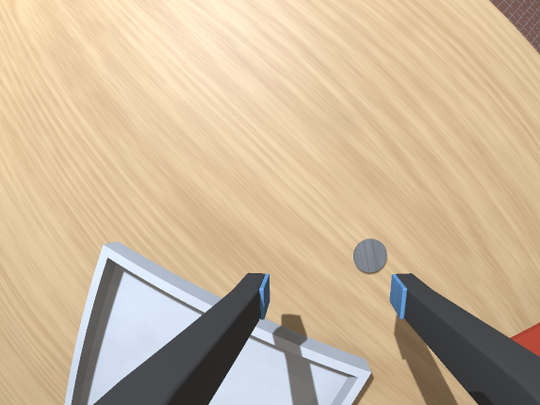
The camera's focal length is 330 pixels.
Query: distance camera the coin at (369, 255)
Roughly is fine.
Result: ~0.18 m
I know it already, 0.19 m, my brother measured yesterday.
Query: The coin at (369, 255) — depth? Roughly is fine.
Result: 0.19 m
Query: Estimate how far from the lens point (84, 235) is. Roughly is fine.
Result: ~0.21 m
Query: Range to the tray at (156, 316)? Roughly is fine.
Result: ~0.2 m
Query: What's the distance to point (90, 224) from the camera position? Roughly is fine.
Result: ~0.21 m
